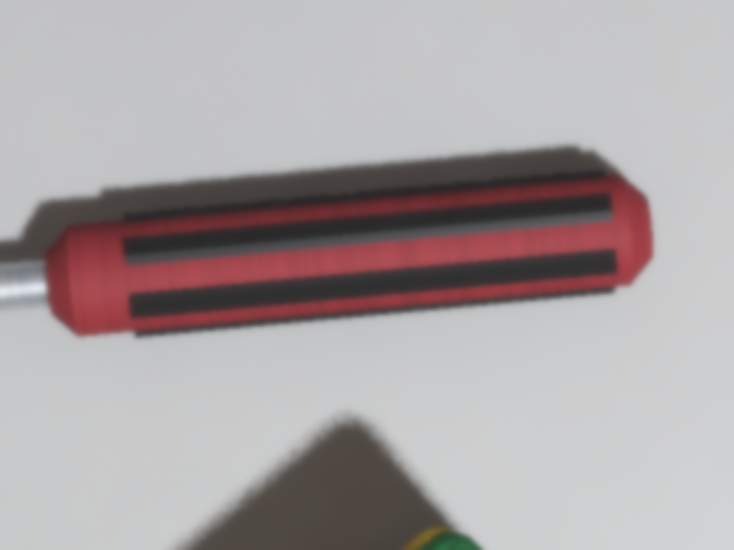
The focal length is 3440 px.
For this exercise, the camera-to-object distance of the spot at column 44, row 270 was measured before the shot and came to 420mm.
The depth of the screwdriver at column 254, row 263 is 416mm.
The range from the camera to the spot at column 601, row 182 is 421mm.
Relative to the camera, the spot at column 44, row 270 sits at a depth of 420mm.
